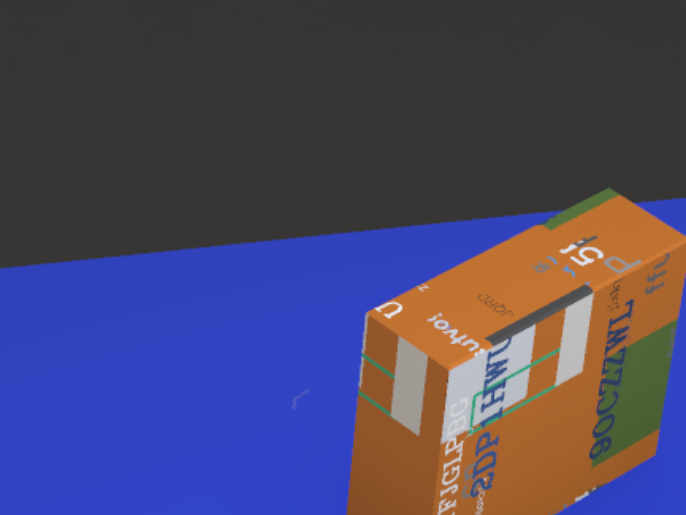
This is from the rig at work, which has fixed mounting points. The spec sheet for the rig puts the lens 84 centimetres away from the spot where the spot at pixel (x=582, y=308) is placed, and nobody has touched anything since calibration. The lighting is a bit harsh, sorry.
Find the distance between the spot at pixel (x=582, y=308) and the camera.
84 centimetres
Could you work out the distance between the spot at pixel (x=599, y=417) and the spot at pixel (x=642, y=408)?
2 centimetres
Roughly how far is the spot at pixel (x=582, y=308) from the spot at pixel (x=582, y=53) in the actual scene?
182 centimetres
